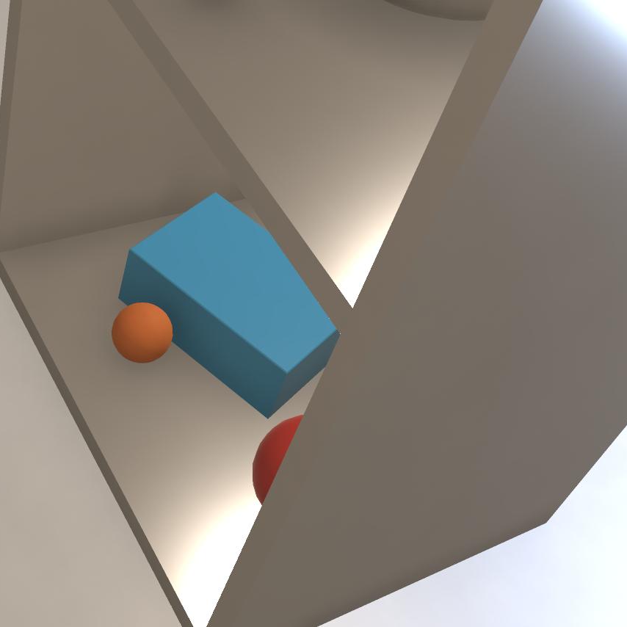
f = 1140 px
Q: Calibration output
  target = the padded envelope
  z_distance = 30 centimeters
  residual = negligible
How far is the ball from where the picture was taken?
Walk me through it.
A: Physical span ~ 4.1 cm
Edges: (111, 332), (172, 332)
Span in pixels = 172 - 111 = 61 px
Depth = focal length * physical span / span in pixels = 1140 * 4.1 / 61 = 76.6 cm
